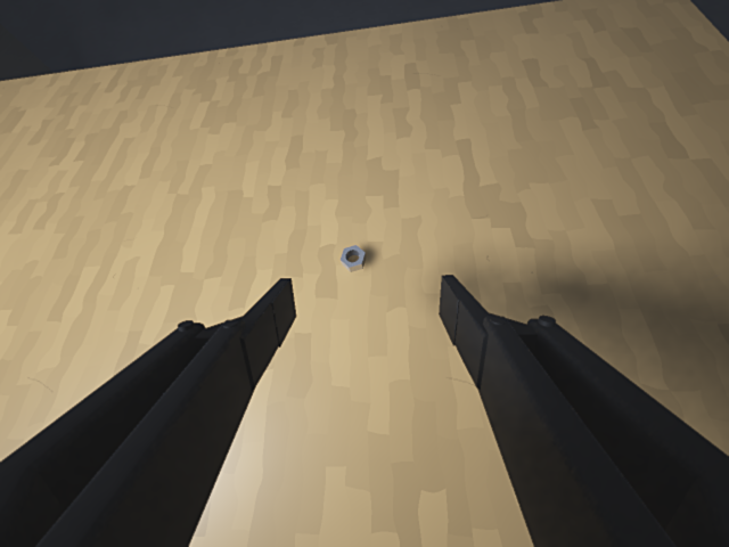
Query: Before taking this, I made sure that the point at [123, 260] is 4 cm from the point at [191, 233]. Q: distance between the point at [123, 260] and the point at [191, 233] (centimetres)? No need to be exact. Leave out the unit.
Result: 4
